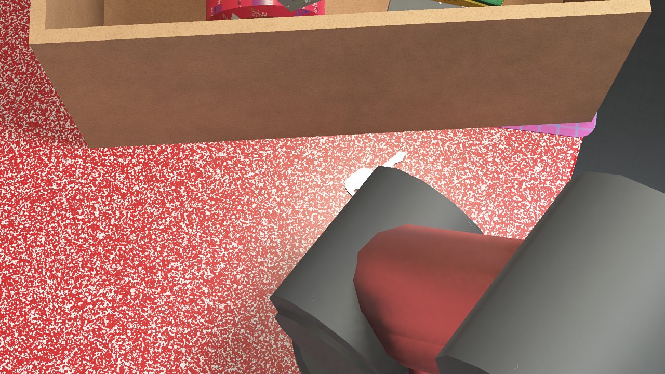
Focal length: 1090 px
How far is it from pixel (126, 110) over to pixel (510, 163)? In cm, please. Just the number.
28.5

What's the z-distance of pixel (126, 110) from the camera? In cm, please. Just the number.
76

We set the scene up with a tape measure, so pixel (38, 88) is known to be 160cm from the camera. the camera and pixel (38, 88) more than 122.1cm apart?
yep

